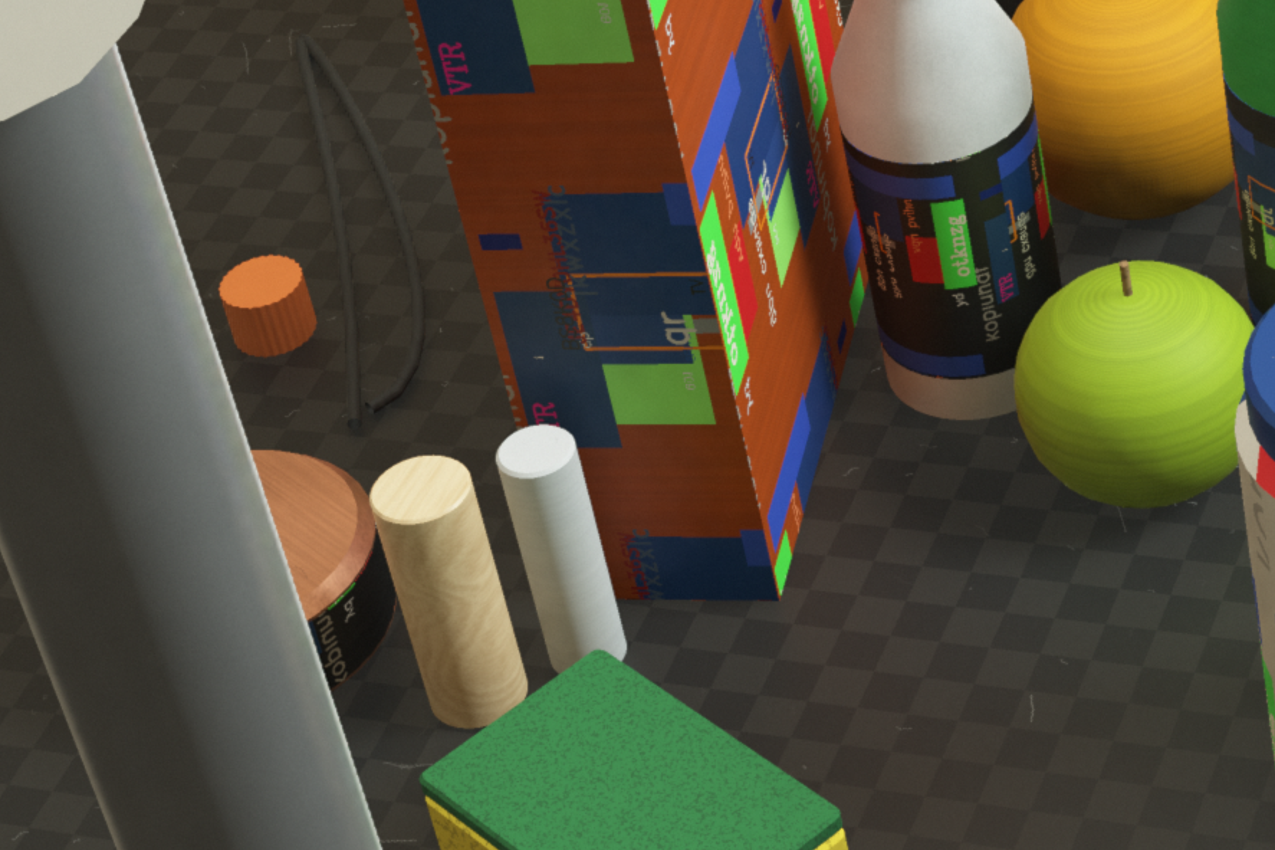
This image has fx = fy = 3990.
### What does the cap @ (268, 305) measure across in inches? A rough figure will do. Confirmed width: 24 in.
I think there's been a mix-up: it looks like 1 in, not 24 in.

